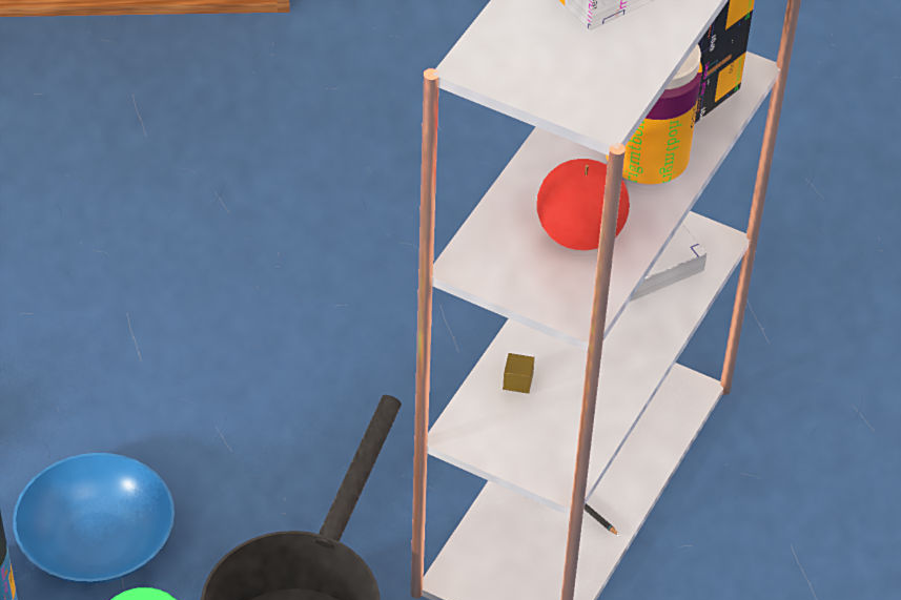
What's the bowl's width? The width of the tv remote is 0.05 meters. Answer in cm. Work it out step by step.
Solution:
Distance ≈ 247.2 cm
Opposite edges: (13, 518), (172, 518)
Size in pixels = 172 - 13 = 159 px
Focal length ≈ 2480 px
Real size = distance * size in pixels / focal length = 247.2 * 159 / 2480 = 15.8 cm
